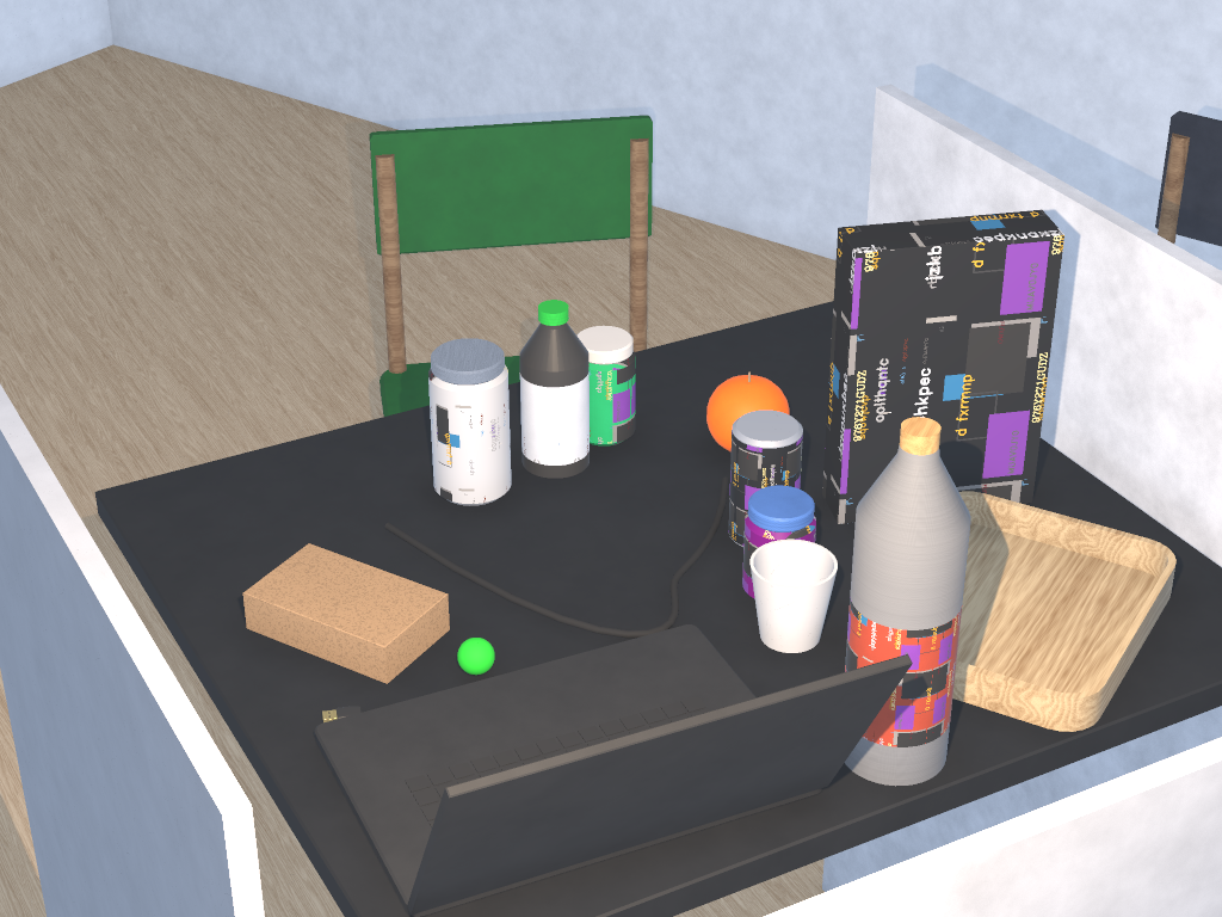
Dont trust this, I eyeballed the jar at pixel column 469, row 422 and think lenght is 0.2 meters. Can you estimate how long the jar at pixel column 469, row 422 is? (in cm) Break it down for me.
Distance ~ 205.5 cm
Opposite edges: (466, 338), (473, 505)
Span in pixels = sqrt((473 - 466)**2 + (505 - 338)**2) = 167 px
Focal length ~ 2120 px
Real span = distance * span in pixels / focal length = 205.5 * 167 / 2120 = 16.2 cm
